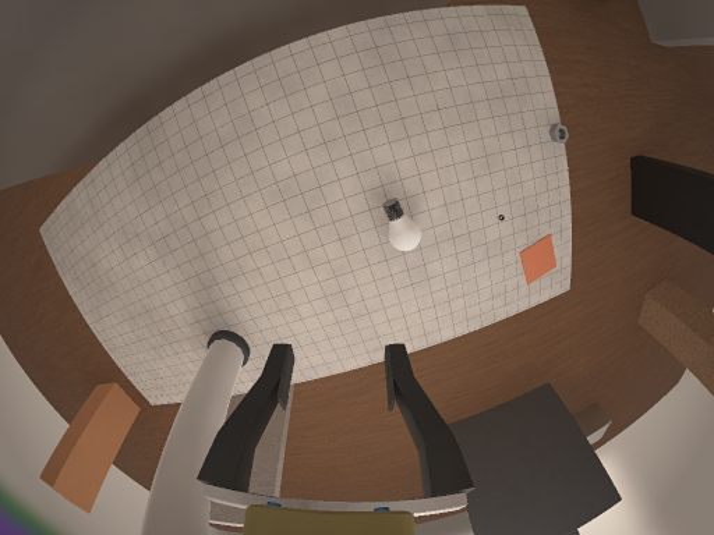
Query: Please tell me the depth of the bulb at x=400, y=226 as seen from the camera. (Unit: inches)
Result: approx. 15.6 inches
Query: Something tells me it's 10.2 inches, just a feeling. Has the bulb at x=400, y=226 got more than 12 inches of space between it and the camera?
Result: yep
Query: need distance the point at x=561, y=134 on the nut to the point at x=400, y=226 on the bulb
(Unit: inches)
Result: approx. 13.8 inches
